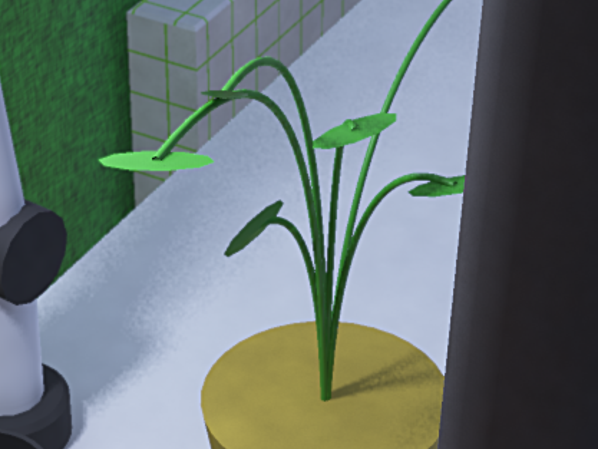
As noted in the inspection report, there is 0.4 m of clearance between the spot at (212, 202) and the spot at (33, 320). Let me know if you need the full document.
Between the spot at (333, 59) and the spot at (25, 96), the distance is 0.6 m.
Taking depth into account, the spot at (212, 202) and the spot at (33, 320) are 0.4 m apart.
